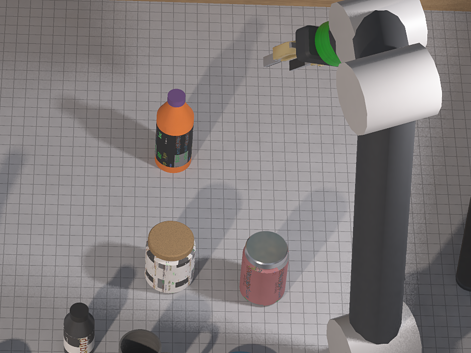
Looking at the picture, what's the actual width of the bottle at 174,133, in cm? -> about 6cm
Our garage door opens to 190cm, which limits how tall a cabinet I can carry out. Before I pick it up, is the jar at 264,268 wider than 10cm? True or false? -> false
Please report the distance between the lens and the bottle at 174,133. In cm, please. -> about 385cm
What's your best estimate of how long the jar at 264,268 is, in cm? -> about 13cm
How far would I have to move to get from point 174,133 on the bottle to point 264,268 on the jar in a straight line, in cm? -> about 31cm
